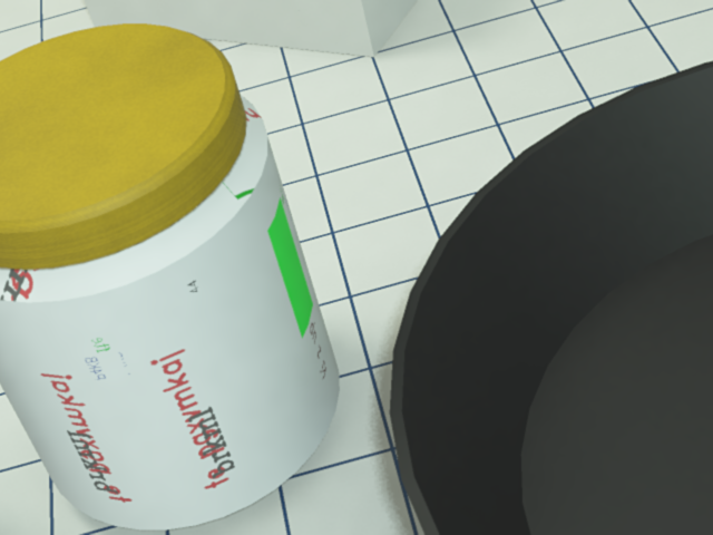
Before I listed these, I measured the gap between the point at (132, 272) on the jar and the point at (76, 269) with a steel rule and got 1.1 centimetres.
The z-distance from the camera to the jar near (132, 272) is 27.3 centimetres.
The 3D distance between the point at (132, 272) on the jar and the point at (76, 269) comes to 1.1 centimetres.
